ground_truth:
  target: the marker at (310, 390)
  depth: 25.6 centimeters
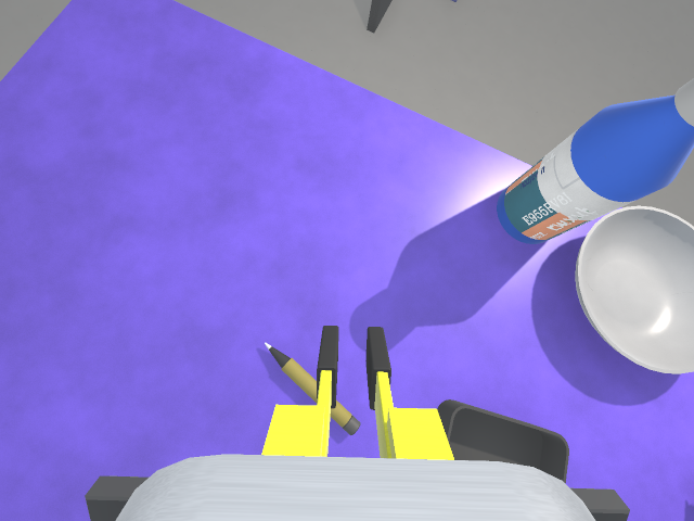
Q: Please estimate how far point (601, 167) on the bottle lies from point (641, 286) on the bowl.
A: 16.5 centimeters
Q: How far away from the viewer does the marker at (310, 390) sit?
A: The depth is 25.6 centimeters.
